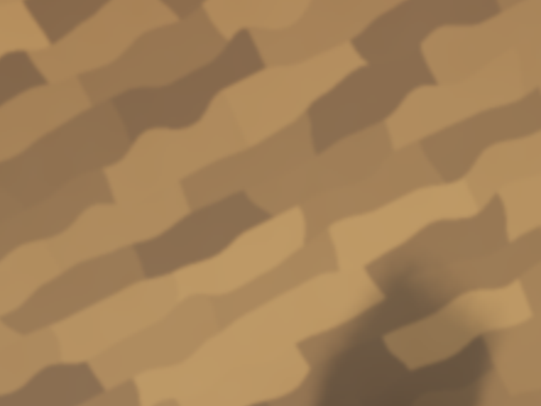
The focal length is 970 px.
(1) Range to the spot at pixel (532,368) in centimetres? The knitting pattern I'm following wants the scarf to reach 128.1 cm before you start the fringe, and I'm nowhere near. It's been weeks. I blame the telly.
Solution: 21.1 cm.
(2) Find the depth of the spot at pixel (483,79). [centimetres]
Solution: 19.9 cm.
